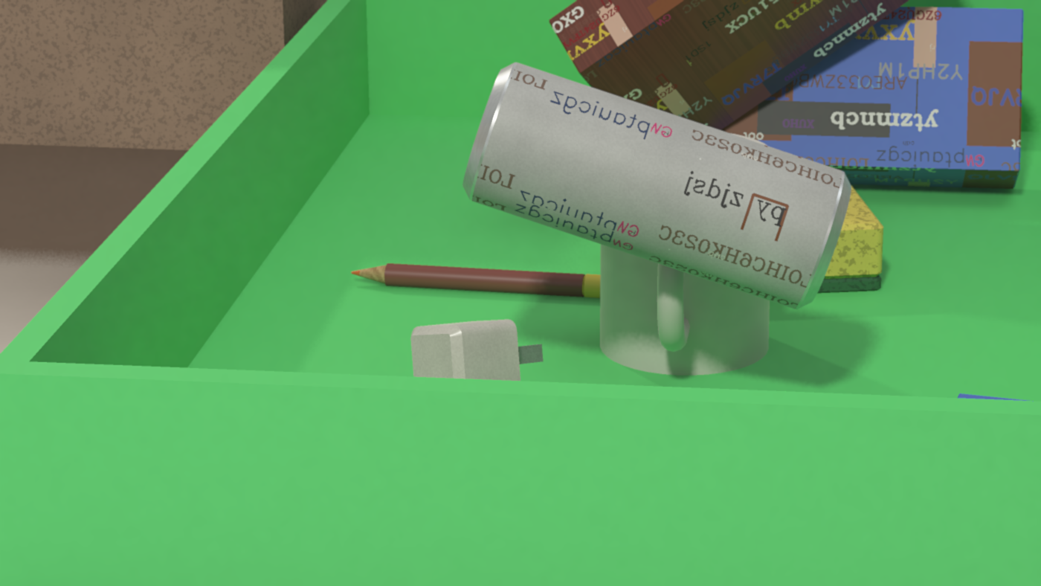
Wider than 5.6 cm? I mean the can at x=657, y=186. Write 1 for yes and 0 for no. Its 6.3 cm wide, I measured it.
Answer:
1
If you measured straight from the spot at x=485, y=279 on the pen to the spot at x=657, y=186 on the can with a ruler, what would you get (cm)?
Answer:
24.1
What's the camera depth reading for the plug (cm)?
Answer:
106
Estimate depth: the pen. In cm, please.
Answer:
131.8
